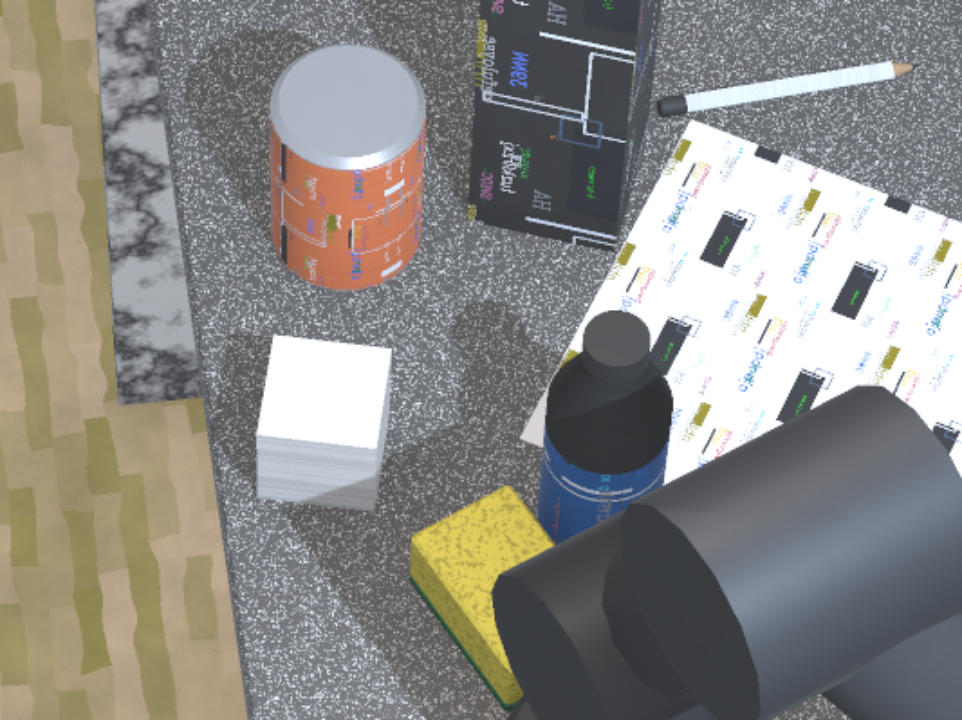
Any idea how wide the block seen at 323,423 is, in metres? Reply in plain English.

0.06 metres

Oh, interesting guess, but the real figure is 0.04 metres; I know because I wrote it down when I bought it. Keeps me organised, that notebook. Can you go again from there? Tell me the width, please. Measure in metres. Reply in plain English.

Using the given value, 0.04 metres.

